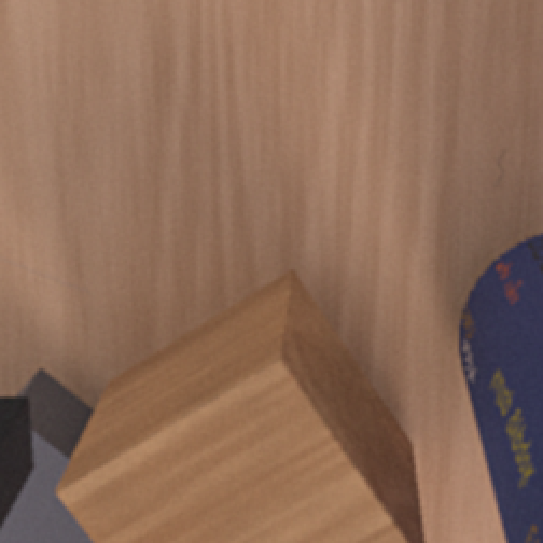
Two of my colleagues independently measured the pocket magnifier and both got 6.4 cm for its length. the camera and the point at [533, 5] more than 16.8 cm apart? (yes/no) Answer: yes
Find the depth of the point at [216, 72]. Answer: approx. 24.6 cm
